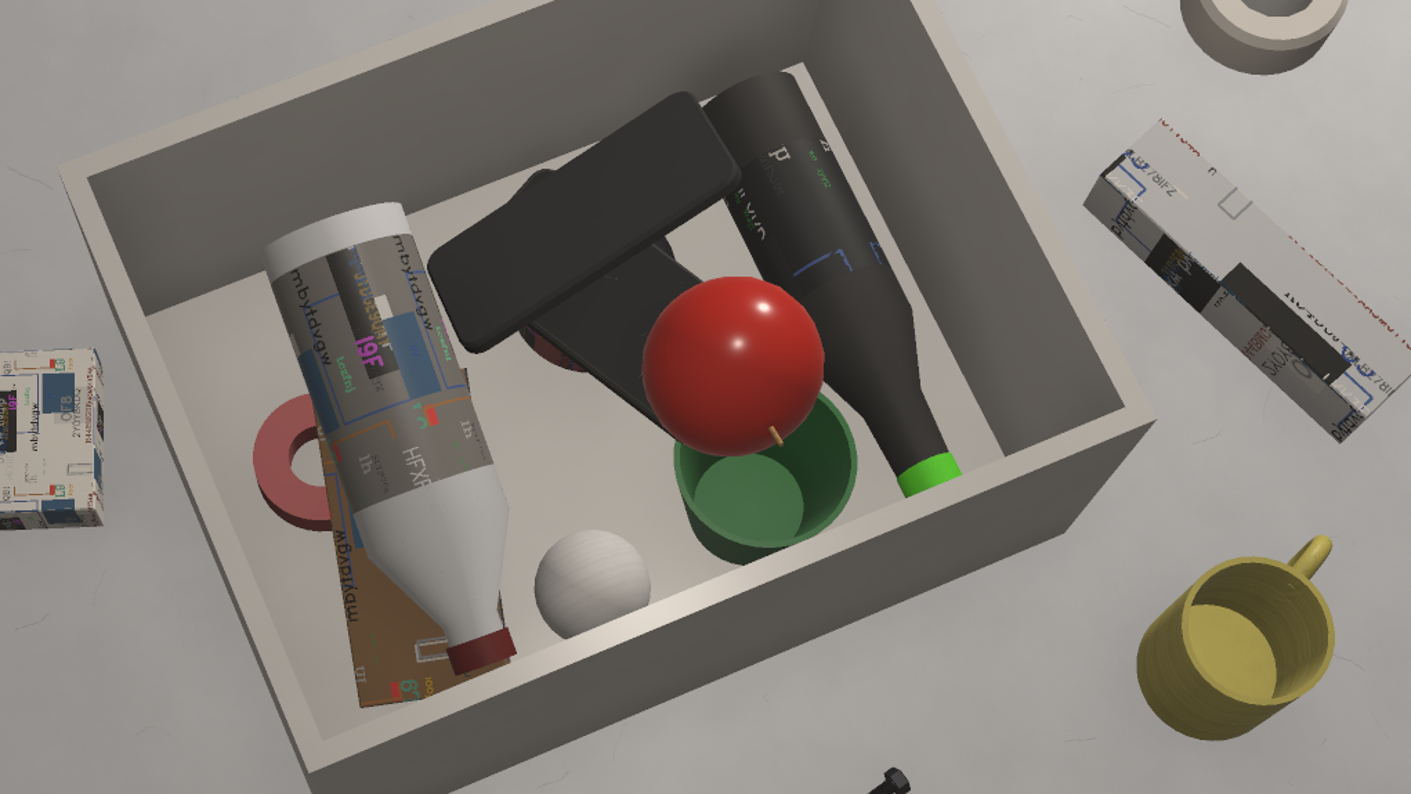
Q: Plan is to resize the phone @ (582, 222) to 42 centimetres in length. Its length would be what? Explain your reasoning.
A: Distance from the camera ≈ 110.0 cm
Endpoints: (445, 309), (717, 133)
Size in the image = √((717 − 445)² + (309 − 133)²) = 324 px
Focal length ≈ 2370 px
Actual size = distance from the camera × size in the image / focal length = 110.0 × 324 / 2370 = 15.0 cm
